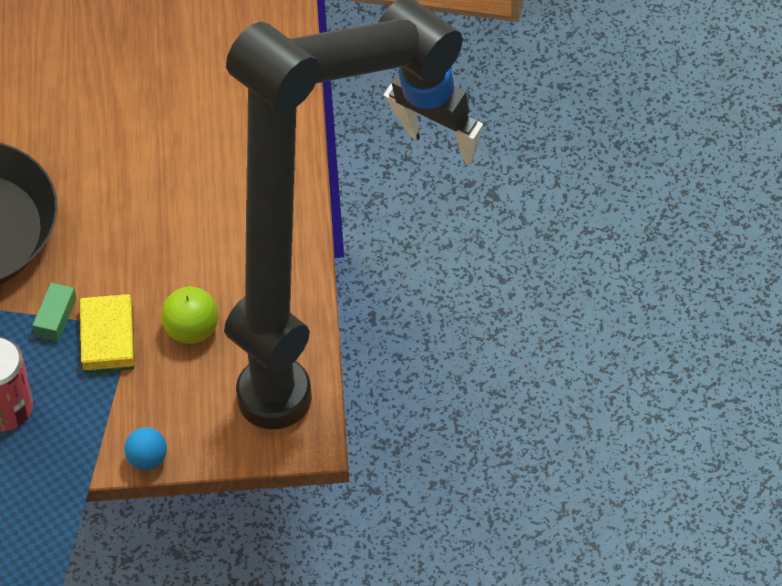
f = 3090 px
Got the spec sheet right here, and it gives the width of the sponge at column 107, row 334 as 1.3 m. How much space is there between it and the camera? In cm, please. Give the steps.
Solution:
1.3 m can't be right, so I'll go by the picture.
Physical span ≈ 6.5 cm
Endpoints: (81, 334), (132, 333)
Span in the image = √((132 - 81)² + (334 - 333)²) = 51 px
Depth = focal length × physical span / span in the image = 3090 × 6.5 / 51 = 393.8 cm
